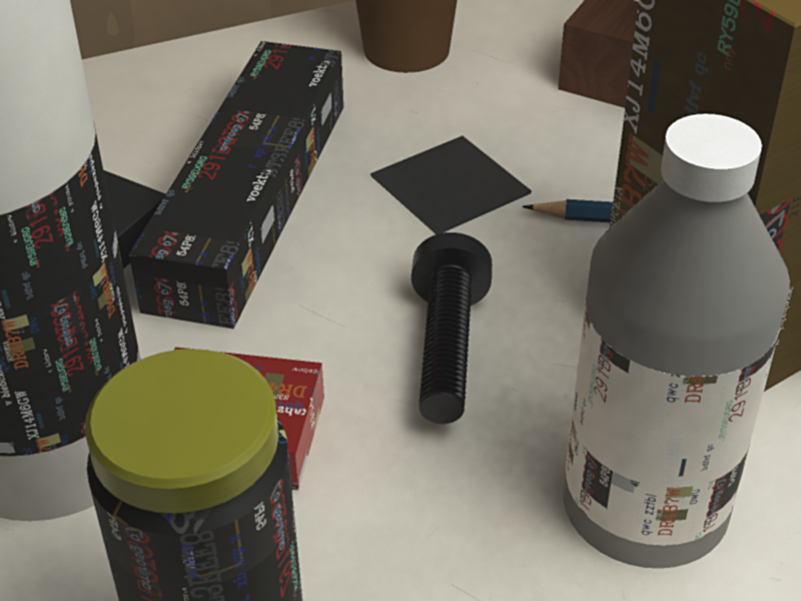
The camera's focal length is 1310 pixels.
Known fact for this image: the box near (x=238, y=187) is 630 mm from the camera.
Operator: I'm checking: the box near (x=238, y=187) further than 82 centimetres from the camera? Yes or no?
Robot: no
